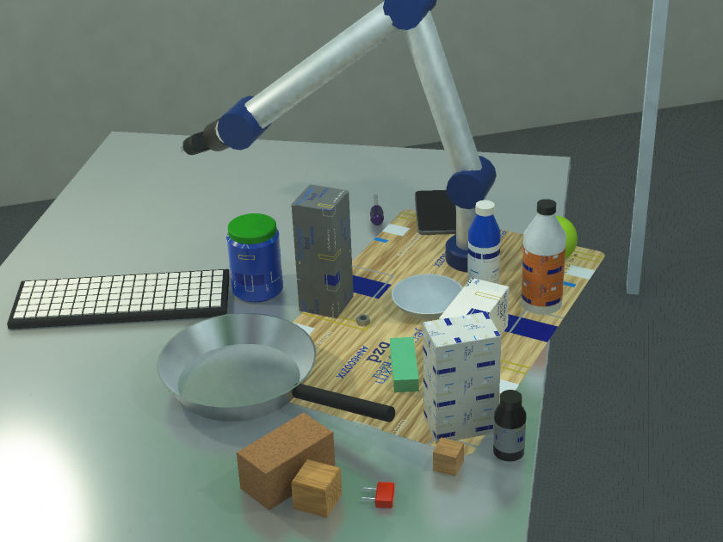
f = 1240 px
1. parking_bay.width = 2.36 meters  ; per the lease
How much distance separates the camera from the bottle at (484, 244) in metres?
~2 meters
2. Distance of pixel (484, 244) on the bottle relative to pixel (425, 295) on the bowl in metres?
~0.14 meters
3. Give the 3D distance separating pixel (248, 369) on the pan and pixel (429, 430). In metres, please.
~0.31 meters
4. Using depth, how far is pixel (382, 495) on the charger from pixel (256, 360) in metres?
~0.38 meters
